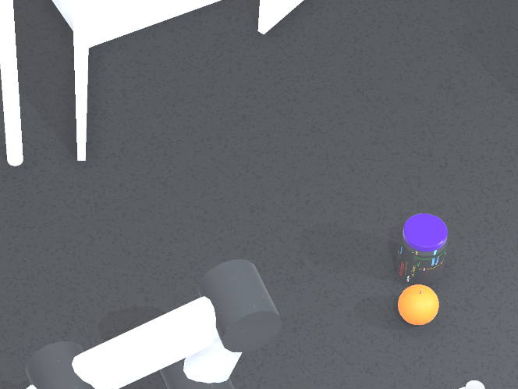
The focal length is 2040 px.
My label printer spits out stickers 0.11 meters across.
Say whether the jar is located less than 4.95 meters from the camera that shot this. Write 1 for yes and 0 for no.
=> 1
